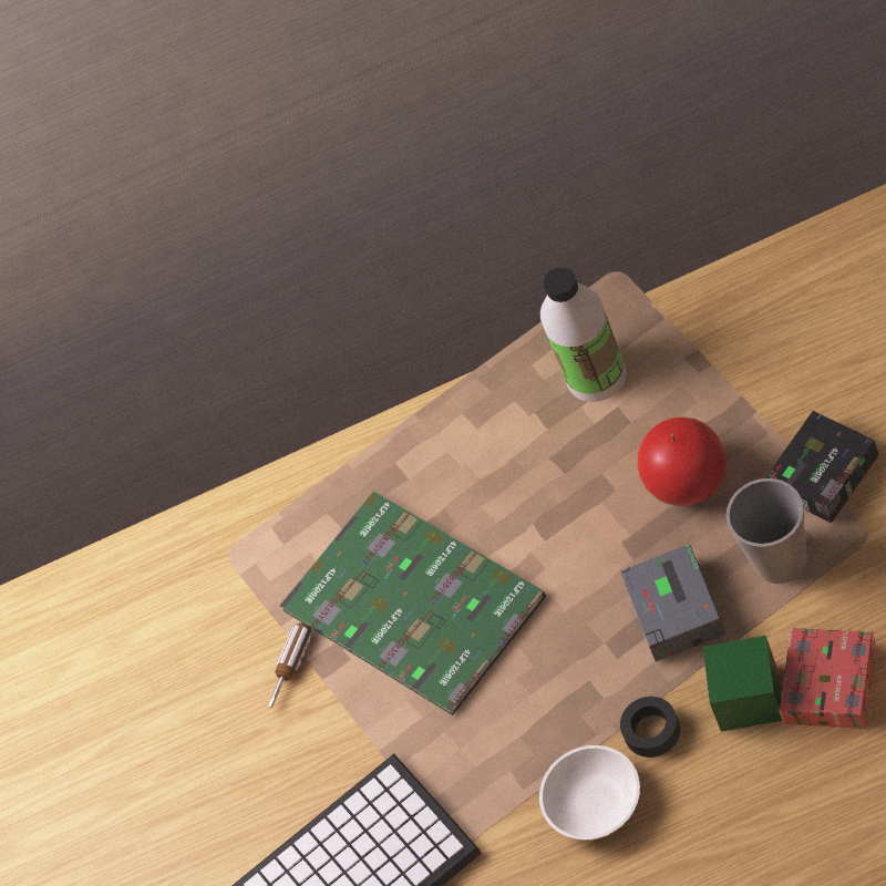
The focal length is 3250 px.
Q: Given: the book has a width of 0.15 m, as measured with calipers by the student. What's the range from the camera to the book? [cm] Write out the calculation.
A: Real span = 15.0 cm (your figure)
Edges: (372, 666), (452, 537)
Span in the image = √((452 - 372)² + (666 - 537)²) = 152 px
Distance from the camera = focal length × real span / span in the image = 3250 × 15.0 / 152 = 320.7 cm
